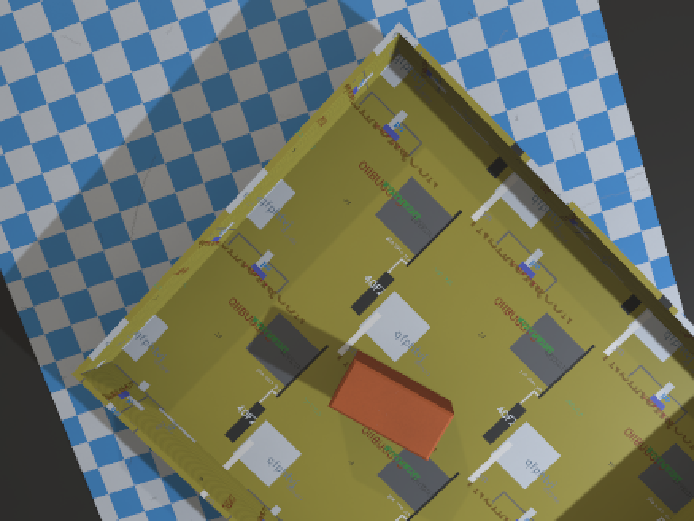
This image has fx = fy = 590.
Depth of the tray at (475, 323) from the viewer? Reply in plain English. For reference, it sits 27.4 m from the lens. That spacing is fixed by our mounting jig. About 27.4 centimeters, going by the photo. Is 27.4 m a typo?
